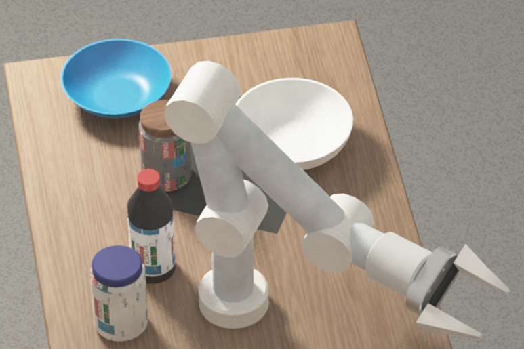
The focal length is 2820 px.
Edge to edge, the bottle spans 6 cm.
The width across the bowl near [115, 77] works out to 16 cm.
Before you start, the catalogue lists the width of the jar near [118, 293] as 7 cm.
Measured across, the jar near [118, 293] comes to 7 cm.
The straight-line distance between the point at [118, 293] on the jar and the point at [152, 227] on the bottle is 12 cm.
